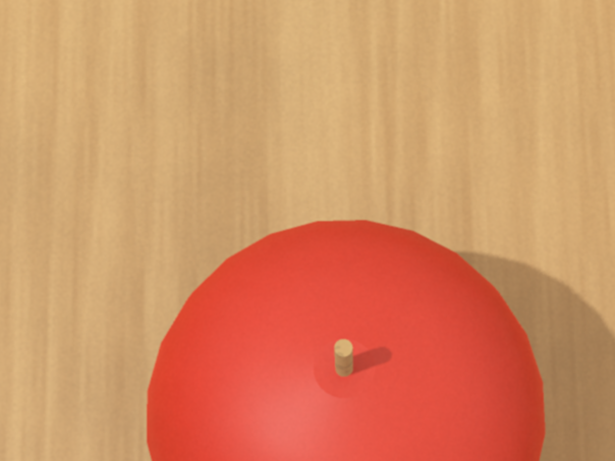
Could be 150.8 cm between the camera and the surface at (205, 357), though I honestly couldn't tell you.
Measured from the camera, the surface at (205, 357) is 31.5 cm away.
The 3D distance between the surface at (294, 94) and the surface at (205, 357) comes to 8.1 cm.
